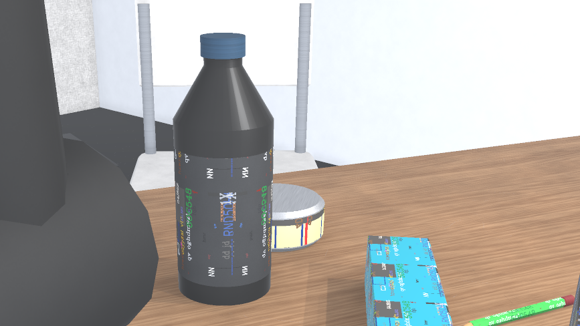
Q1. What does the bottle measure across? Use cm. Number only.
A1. 7

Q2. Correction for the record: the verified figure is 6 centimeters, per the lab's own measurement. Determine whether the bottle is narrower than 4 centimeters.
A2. no

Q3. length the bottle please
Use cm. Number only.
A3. 17

